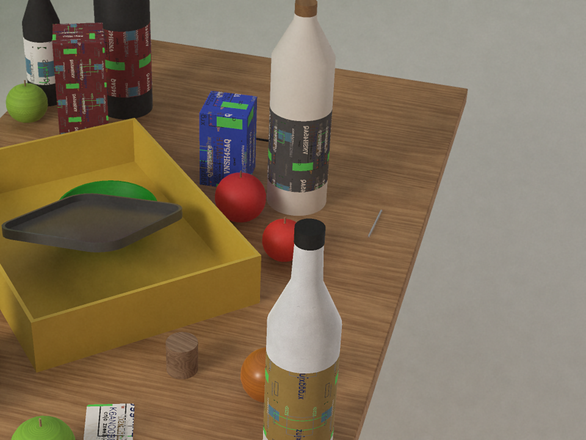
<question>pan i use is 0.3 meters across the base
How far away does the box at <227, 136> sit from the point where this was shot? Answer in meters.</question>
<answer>1.68 meters</answer>
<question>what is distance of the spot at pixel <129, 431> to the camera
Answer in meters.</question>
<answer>1.29 meters</answer>
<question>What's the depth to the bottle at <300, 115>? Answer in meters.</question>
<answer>1.58 meters</answer>
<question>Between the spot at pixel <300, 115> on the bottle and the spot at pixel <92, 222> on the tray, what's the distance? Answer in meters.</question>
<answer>0.32 meters</answer>
